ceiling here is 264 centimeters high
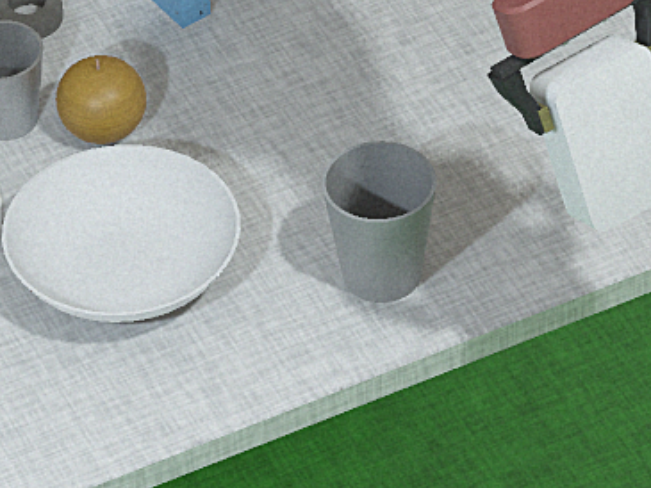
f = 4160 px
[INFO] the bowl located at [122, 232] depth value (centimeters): 330
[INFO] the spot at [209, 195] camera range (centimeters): 329
